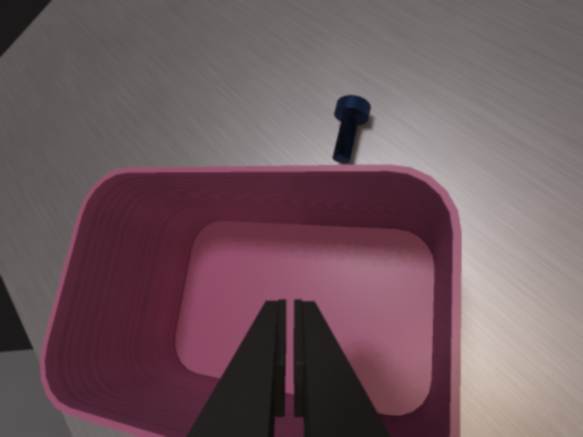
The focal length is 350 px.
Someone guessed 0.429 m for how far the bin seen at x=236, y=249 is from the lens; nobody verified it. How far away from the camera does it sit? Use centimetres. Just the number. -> 19.7
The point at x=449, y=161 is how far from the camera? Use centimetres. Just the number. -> 17.5
